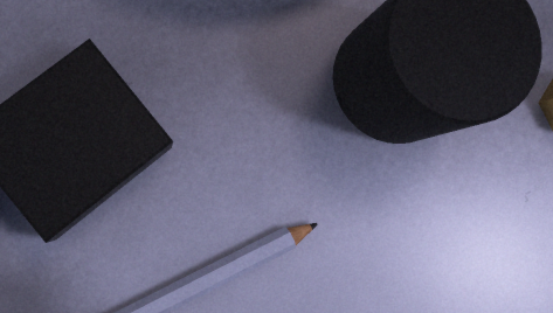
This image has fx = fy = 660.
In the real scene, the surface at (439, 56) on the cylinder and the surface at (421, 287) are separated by 3.3 inches, point to point.
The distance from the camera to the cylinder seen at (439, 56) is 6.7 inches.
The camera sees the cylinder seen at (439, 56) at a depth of 6.7 inches.
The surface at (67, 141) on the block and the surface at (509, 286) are 5.8 inches apart.
